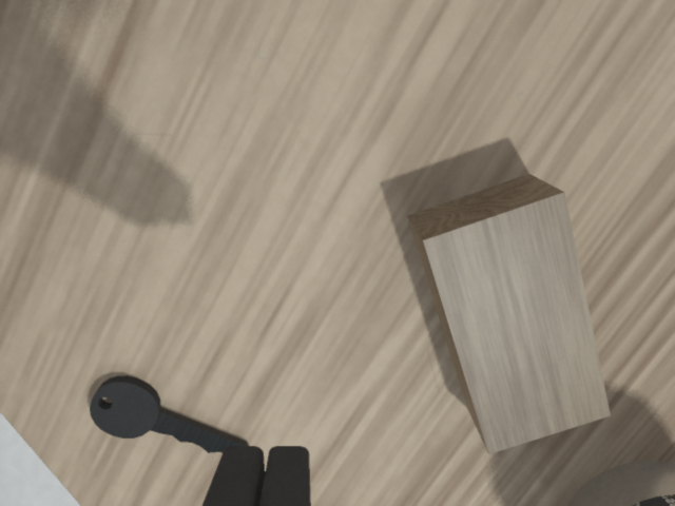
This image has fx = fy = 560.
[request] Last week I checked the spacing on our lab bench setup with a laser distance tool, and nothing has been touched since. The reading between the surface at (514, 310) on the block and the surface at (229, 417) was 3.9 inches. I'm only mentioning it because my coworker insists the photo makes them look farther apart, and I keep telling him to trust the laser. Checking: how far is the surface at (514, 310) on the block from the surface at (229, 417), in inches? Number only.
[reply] 3.9
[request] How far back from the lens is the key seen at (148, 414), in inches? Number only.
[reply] 7.1
